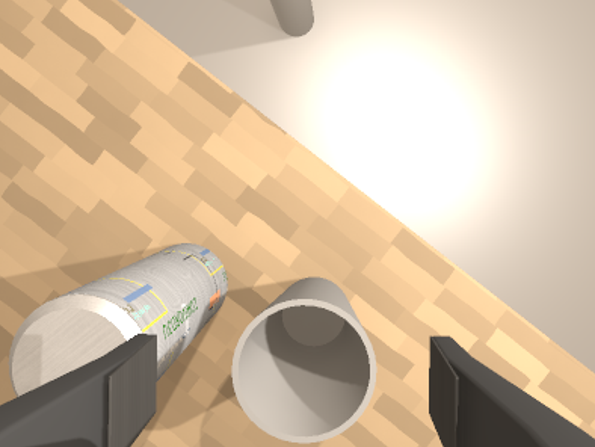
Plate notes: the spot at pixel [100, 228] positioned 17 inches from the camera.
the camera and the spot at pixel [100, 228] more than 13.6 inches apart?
yes

